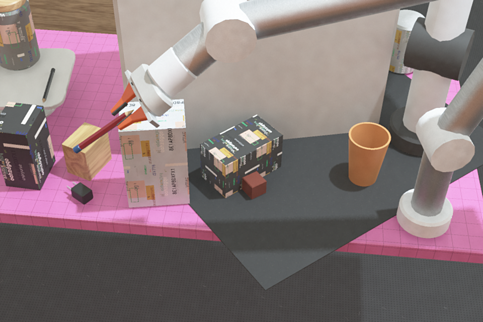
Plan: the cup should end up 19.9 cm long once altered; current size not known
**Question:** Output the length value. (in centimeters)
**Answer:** 10.7

